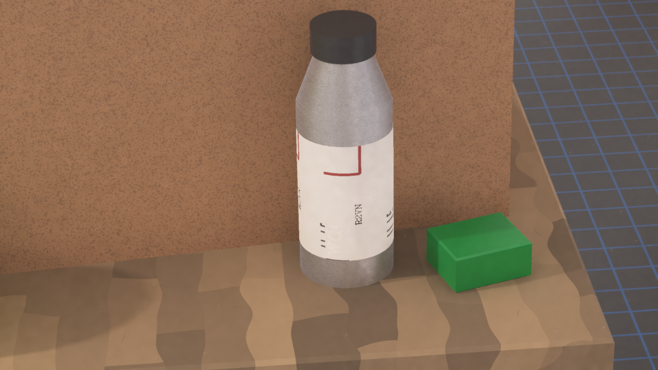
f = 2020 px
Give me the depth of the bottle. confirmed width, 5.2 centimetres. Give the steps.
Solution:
Real span ≈ 5.2 cm, as given
Edges: (297, 149), (393, 148)
Apparent span = √((393 − 297)² + (149 − 148)²) = 96 px
Depth = focal length × real span / apparent span = 2020 × 5.2 / 96 = 109.4 cm
